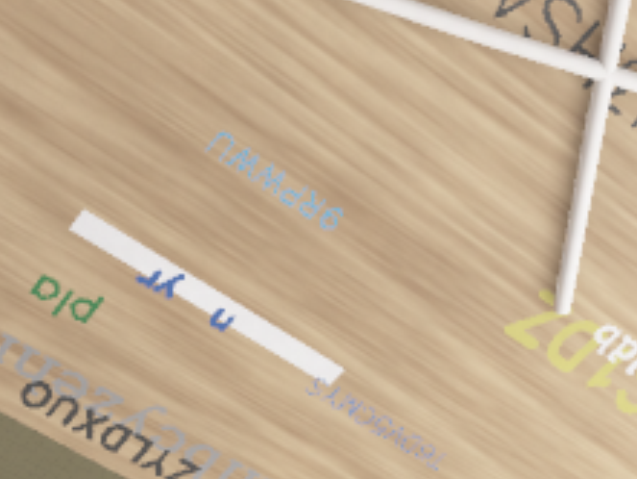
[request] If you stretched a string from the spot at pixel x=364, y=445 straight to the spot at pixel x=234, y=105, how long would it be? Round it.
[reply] 6 inches.
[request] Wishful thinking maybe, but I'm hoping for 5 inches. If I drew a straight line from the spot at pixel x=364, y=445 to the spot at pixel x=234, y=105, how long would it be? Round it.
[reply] 6 inches.
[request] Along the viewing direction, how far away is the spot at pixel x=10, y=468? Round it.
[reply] 61 inches.
